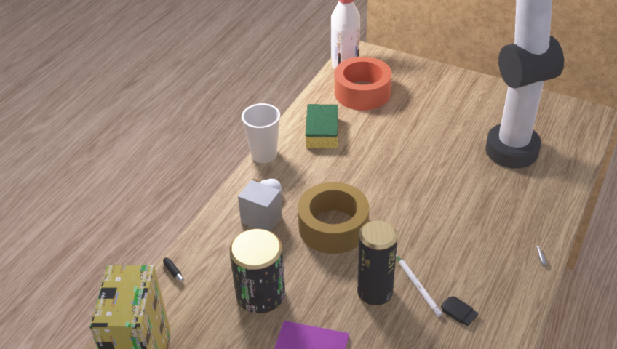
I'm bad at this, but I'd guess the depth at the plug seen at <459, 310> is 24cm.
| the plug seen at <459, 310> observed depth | 110.2cm. |
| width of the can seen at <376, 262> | 5.1cm. |
